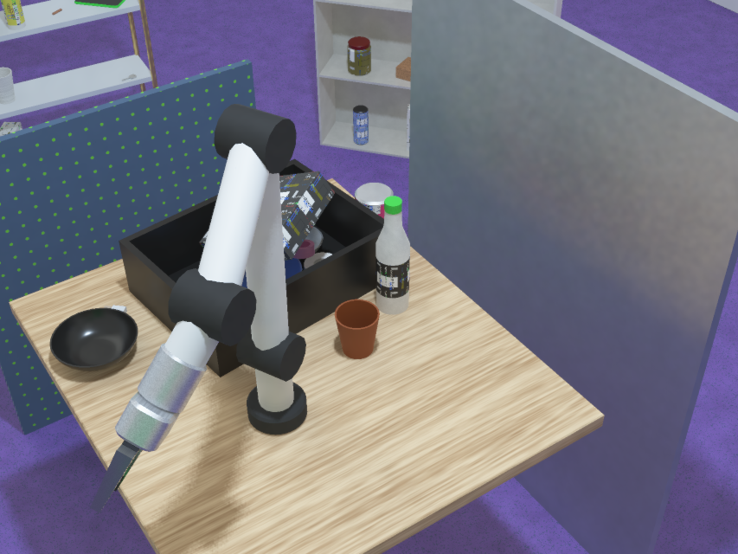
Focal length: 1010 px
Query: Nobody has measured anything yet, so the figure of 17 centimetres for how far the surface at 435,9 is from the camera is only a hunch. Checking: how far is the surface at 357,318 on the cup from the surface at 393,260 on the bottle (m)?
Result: I'd say 0.12 metres.
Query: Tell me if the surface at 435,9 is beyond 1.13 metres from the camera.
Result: Yes
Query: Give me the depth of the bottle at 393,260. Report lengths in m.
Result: About 1.75 metres from the camera.
